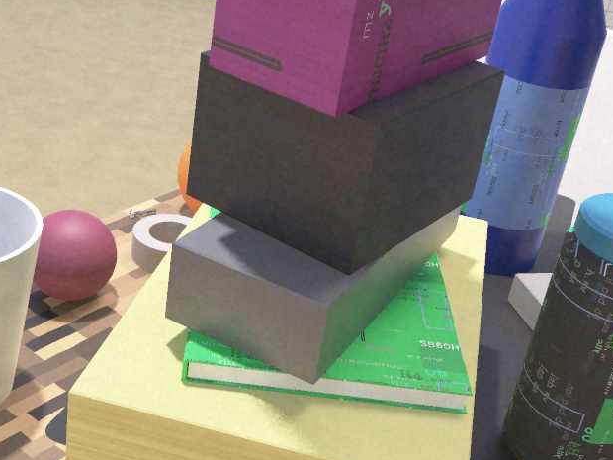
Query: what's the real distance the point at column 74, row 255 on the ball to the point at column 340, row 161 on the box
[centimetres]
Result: 24 cm.
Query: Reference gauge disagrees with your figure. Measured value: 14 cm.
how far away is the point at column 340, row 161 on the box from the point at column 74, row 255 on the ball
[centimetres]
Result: 14 cm.
